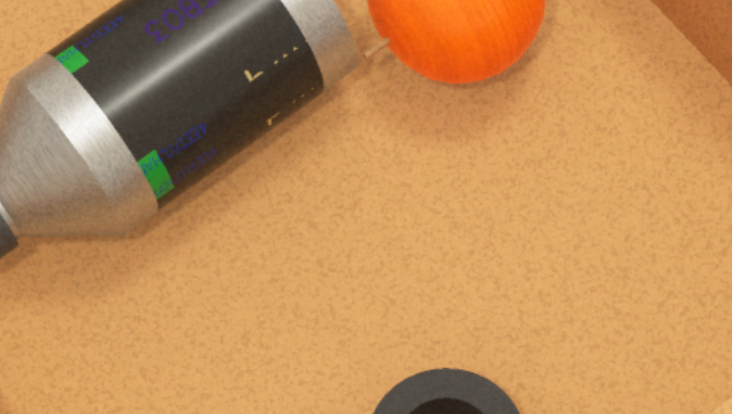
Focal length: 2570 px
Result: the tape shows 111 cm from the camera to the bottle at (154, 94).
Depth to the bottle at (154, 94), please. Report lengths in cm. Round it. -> 111 cm
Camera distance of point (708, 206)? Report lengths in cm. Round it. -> 117 cm
